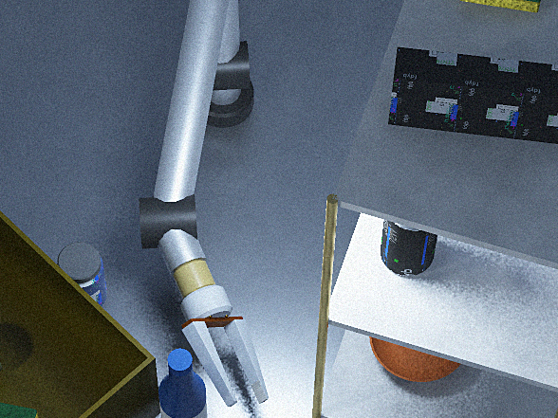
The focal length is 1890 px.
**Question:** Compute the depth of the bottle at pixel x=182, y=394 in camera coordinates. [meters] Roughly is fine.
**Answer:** 2.4

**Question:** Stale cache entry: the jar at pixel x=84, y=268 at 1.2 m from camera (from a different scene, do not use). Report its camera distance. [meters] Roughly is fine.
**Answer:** 2.5

